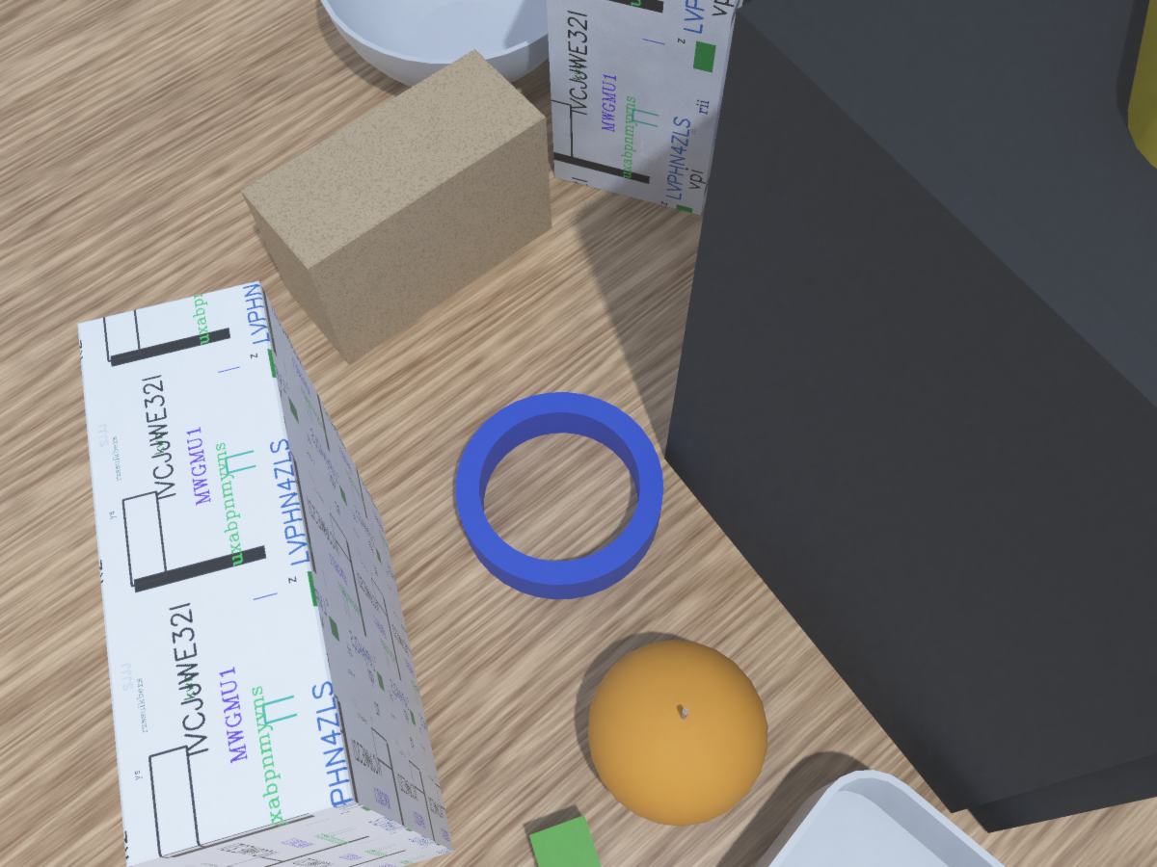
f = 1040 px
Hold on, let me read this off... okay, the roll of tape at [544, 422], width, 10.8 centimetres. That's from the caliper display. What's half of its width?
5.4 centimetres
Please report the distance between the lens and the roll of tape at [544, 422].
about 57.5 centimetres
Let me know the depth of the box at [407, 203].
about 53.5 centimetres
